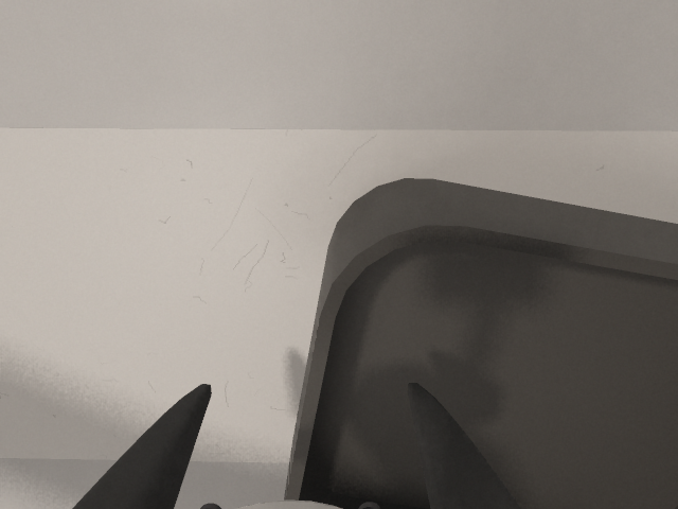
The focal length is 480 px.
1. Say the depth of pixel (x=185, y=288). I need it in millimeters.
265 mm
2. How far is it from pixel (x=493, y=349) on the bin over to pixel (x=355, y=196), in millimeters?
118 mm
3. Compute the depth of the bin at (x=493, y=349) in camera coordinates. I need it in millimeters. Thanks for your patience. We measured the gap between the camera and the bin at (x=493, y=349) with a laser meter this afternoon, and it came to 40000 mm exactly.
That 40000 mm doesn't fit this picture. I'd estimate 272 mm.
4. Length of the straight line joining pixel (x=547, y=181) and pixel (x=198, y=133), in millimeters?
173 mm
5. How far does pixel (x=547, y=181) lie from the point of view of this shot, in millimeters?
239 mm
